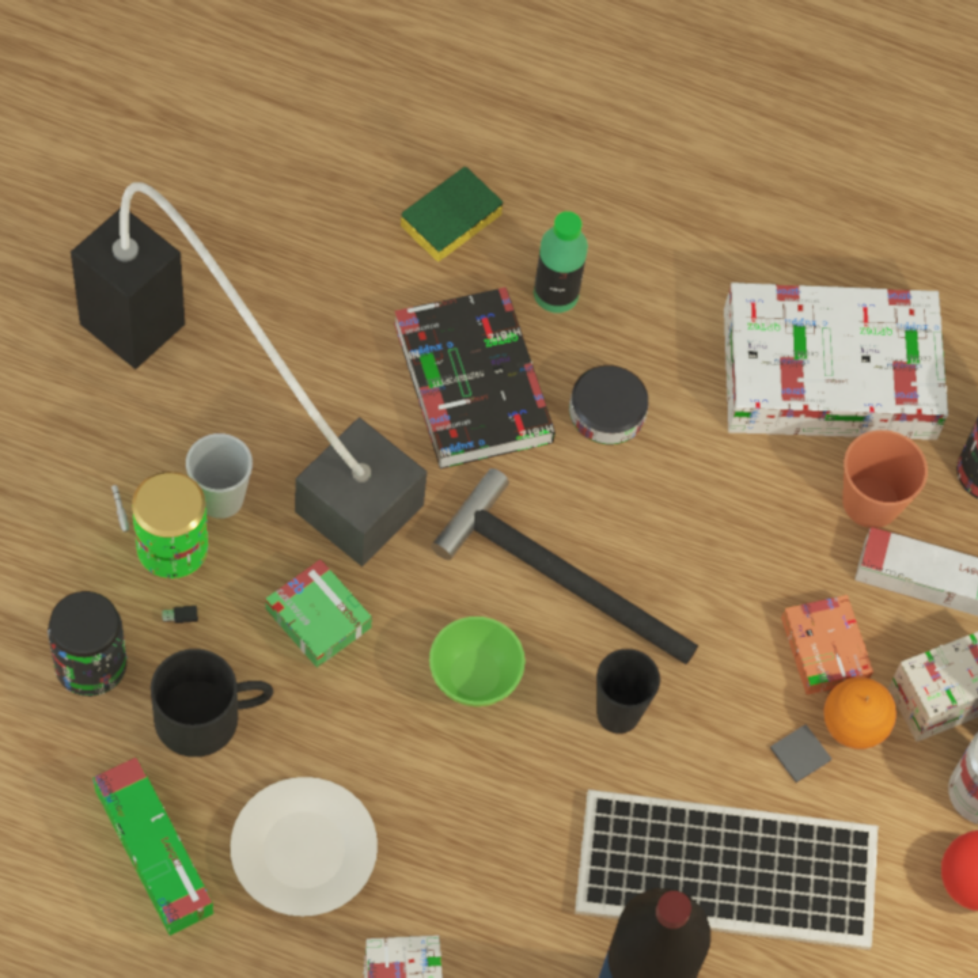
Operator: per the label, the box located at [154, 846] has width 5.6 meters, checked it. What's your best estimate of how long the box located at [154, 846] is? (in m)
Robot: 0.18 meters
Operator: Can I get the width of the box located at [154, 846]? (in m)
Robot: That 5.6 meters doesn't fit this picture. I'd estimate 0.05 meters.
